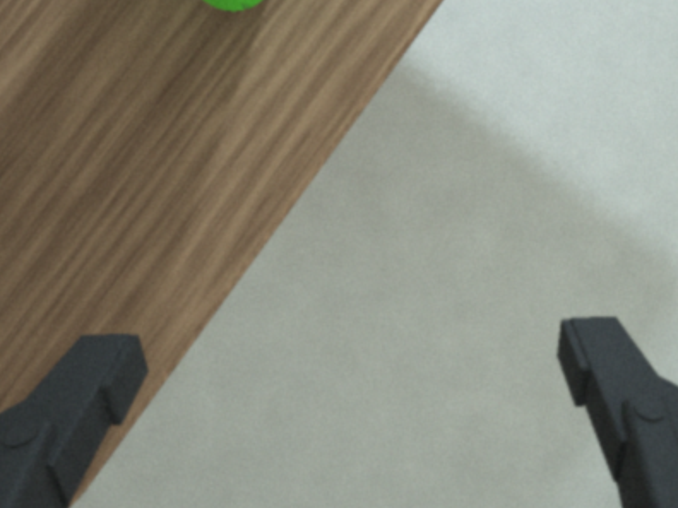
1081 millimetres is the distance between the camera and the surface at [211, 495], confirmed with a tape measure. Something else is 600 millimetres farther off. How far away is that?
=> That would be 1681 millimetres.
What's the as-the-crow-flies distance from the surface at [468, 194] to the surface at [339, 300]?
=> It comes to 286 millimetres.
